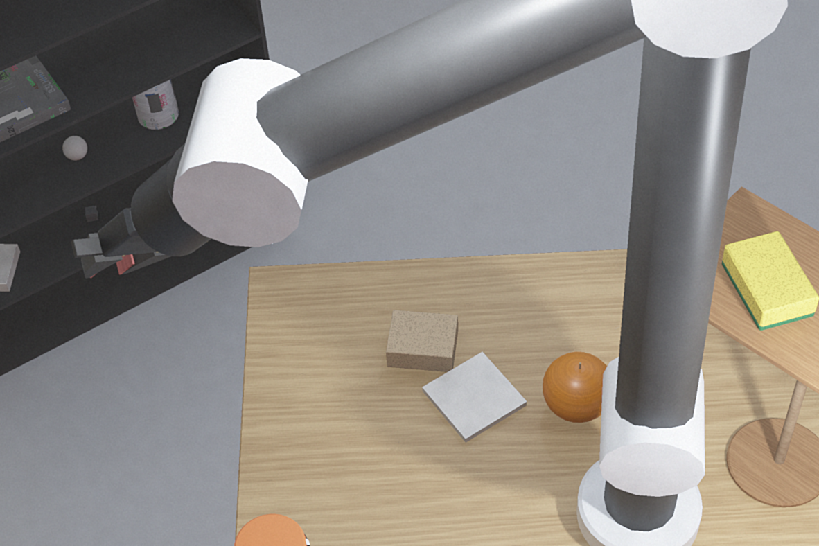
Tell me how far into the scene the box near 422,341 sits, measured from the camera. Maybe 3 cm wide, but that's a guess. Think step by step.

True size ≈ 8.0 cm
Opposite edges: (388, 338), (456, 343)
Size in pixels = √((456 − 388)² + (343 − 338)²) = 68 px
Focal length ≈ 1470 px
Distance = focal length × true size / size in pixels = 1470 × 8.0 / 68 = 172.9 cm
